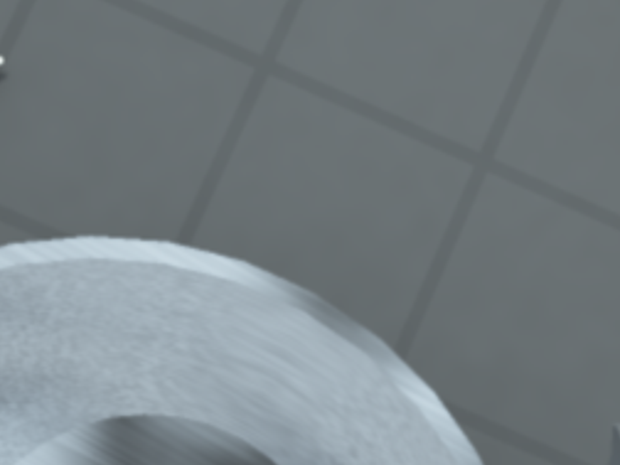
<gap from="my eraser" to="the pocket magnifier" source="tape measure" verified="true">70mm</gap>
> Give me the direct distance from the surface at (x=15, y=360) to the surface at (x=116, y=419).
21mm
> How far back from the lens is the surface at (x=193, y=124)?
178mm
